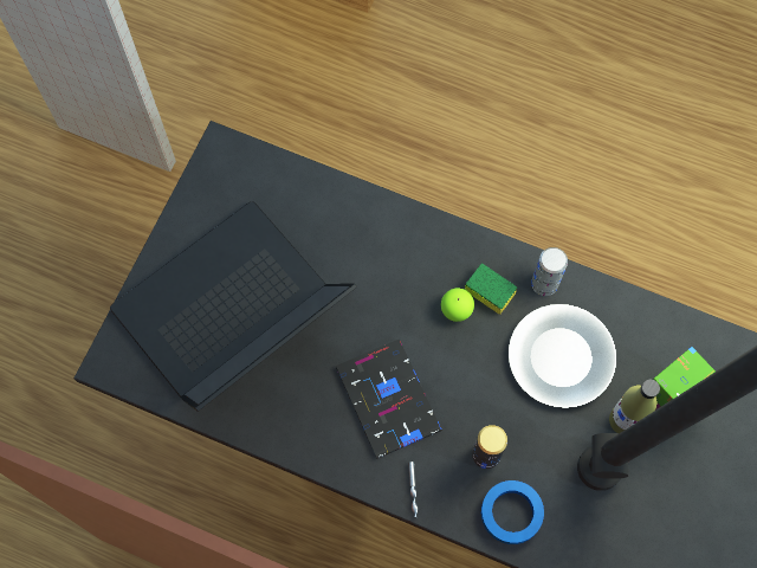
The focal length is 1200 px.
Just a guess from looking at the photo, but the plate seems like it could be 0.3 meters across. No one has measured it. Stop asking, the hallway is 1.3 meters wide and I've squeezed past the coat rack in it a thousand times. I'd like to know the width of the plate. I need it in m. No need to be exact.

0.2 meters

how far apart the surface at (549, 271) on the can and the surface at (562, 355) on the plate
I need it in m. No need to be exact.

0.2 meters

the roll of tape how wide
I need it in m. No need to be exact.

0.1 meters

